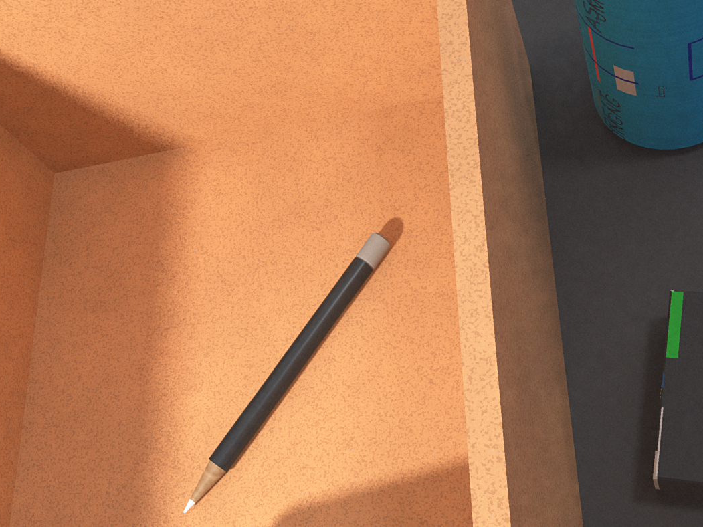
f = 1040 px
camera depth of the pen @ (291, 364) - 17.5 in
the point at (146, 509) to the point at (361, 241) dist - 5.9 in
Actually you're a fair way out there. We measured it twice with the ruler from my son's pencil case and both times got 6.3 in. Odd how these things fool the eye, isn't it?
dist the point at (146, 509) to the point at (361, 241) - 6.3 in
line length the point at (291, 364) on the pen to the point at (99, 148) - 7 in
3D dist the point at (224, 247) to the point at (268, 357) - 2.7 in
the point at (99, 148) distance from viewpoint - 22.1 in
